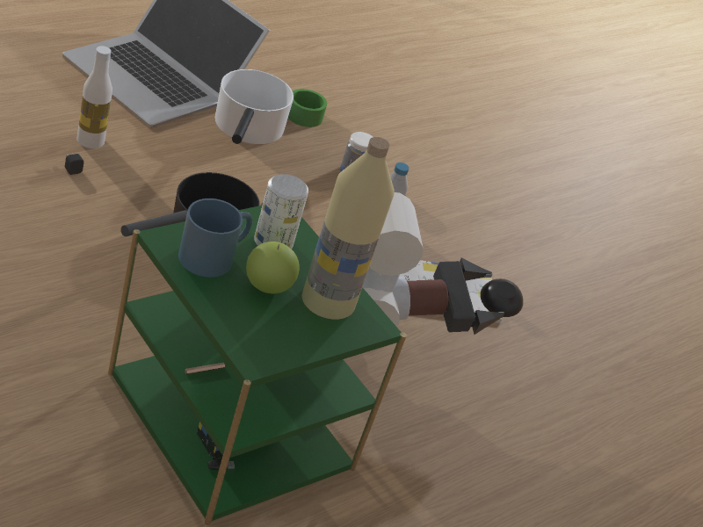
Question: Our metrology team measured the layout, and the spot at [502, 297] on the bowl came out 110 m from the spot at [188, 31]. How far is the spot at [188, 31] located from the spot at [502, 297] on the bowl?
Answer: That 110 m doesn't fit this picture. I'd estimate 112 cm.

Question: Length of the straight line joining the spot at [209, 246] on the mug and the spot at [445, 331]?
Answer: 74 cm

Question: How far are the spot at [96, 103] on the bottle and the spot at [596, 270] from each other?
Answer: 117 cm

